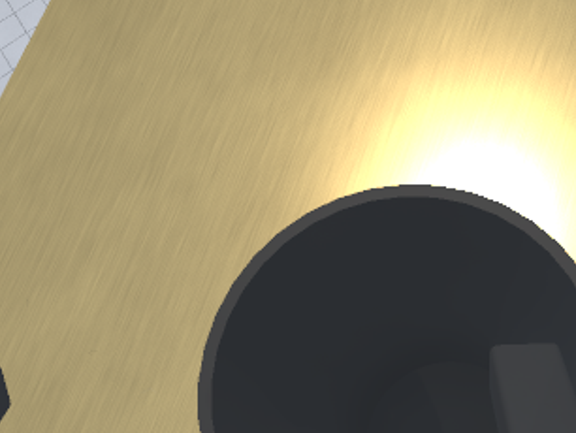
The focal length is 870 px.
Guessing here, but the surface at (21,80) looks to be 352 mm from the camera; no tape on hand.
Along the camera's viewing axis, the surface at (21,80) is 379 mm out.
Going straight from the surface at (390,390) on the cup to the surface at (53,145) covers 171 mm.
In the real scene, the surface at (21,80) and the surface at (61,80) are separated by 18 mm, point to point.
